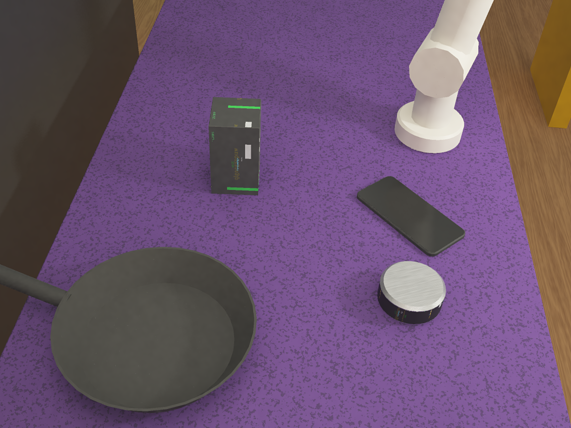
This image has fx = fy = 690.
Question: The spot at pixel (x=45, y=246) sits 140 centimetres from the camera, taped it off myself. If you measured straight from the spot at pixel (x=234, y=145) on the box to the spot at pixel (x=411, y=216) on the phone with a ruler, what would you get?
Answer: 30.9 centimetres

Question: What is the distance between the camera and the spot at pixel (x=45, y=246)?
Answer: 140 centimetres

